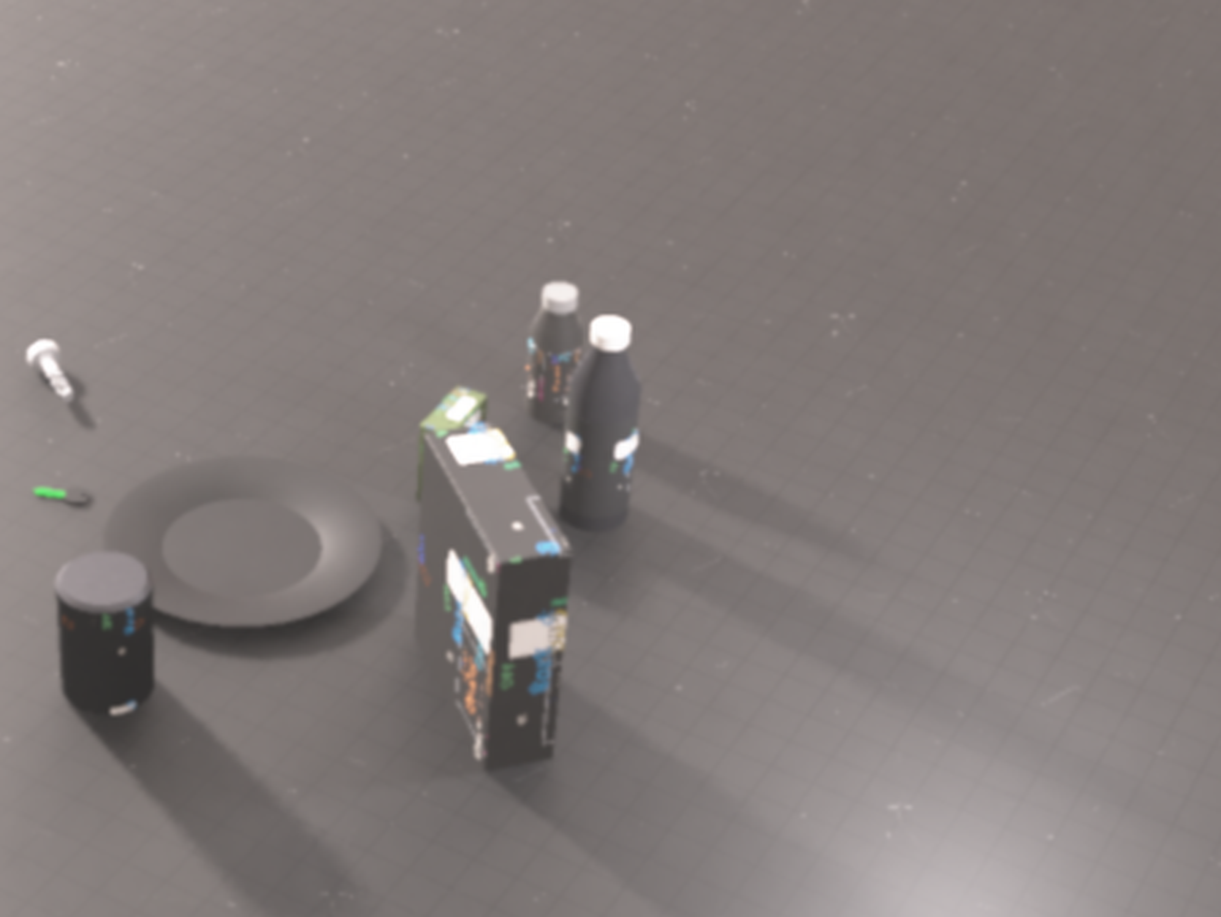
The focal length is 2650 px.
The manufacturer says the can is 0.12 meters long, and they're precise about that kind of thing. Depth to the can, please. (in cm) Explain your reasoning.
Physical span = 12.0 cm (from the question)
Endpoints: (102, 551), (110, 711)
Span in the image = sqrt((110 - 102)^2 + (711 - 551)^2) = 160 px
Depth = focal length * physical span / span in the image = 2650 * 12.0 / 160 = 198.8 cm
